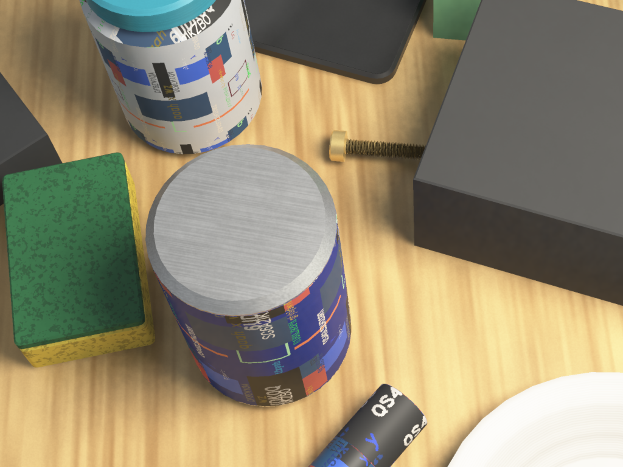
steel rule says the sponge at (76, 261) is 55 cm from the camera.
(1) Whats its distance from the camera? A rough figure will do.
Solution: 55 cm
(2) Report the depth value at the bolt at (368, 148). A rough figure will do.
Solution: about 59 cm
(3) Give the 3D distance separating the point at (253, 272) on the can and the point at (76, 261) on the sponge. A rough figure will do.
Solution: about 13 cm
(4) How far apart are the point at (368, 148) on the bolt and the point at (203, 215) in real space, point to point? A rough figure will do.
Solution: about 14 cm
